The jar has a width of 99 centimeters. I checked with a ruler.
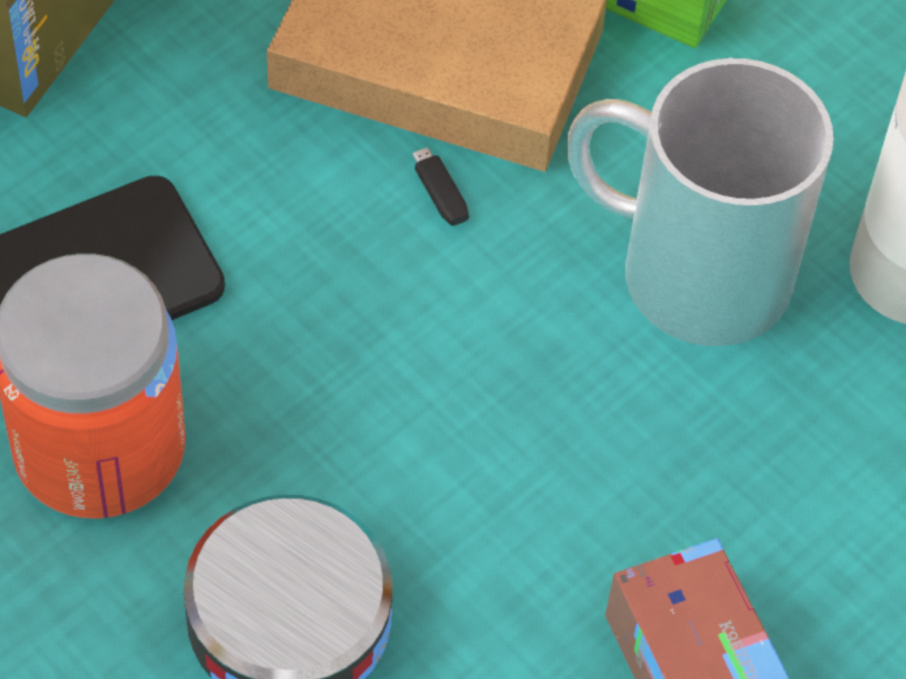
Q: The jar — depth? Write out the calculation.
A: 99 centimeters can't be right, so I'll go by the picture.
Actual span ~ 7.3 cm
Edge pixels: (0, 397), (179, 374)
Apparent span = sqrt((179 - 0)**2 + (397 - 374)**2) = 180 px
Focal length ~ 2590 px
Distance from the camera = focal length * actual span / apparent span = 2590 * 7.3 / 180 = 105.0 cm
